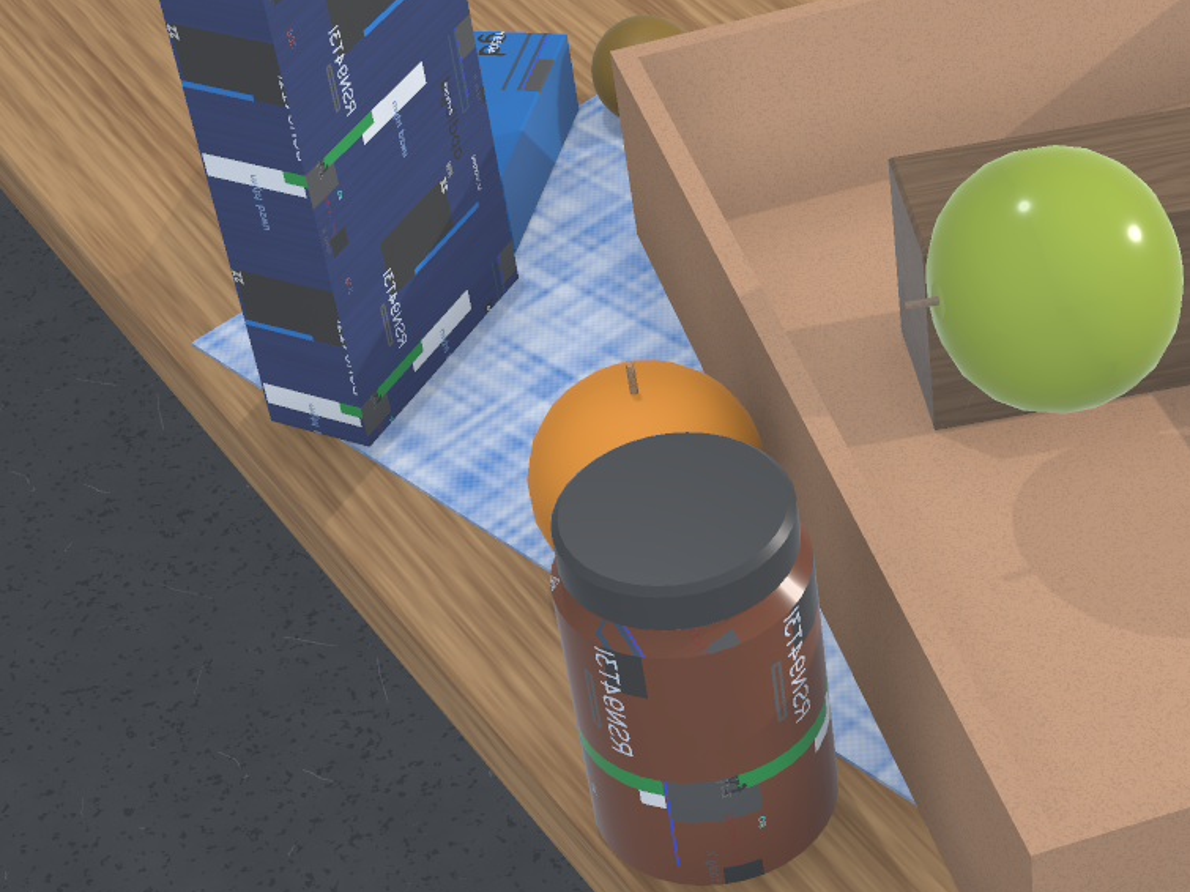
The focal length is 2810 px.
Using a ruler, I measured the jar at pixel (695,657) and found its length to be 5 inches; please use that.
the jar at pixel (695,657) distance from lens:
29 inches
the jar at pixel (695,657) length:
5 inches
